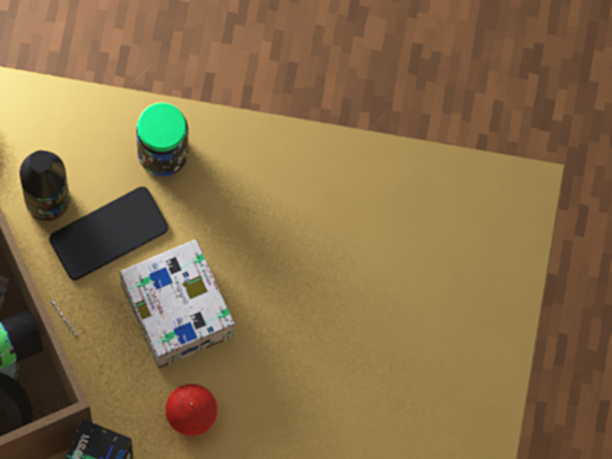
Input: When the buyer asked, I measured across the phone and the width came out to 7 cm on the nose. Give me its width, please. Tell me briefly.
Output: From what you told me, 7 cm.
